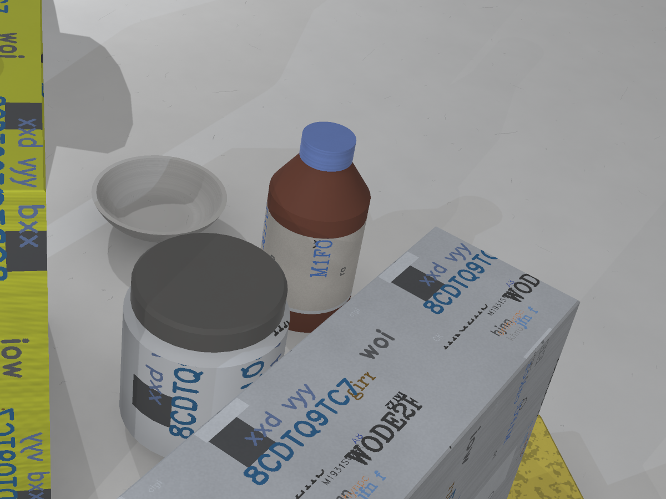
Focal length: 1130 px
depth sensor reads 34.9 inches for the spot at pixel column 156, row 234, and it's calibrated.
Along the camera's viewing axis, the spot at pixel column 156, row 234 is 34.9 inches out.
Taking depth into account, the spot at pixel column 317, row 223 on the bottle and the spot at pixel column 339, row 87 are 15.5 inches apart.
